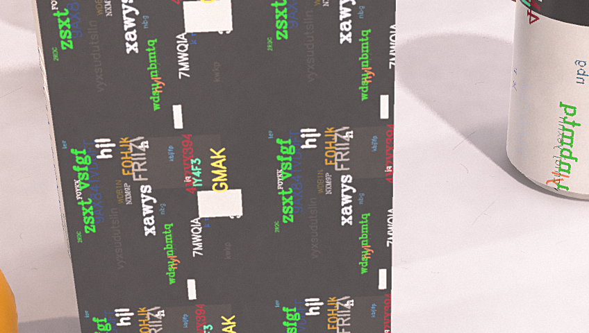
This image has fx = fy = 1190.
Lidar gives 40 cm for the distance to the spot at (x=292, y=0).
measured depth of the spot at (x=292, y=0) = 40 cm
